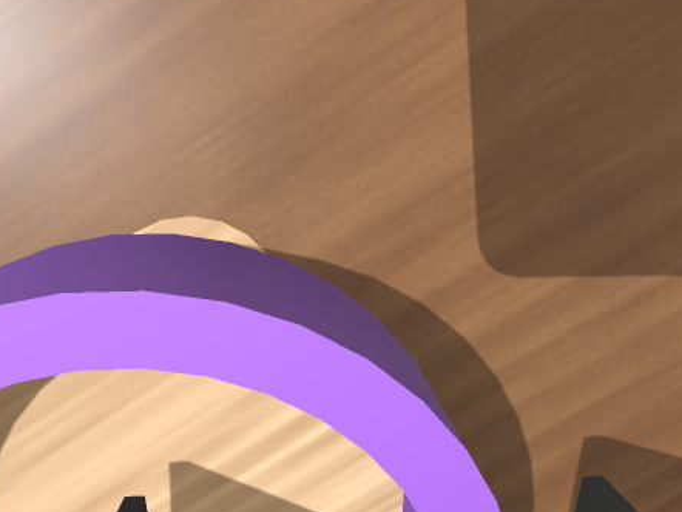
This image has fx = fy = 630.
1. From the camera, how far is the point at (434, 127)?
Somewhere near 9cm.
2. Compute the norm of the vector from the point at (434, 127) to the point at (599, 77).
Looks like 2cm.
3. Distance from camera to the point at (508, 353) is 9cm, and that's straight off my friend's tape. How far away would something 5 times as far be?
That comes to 45cm.
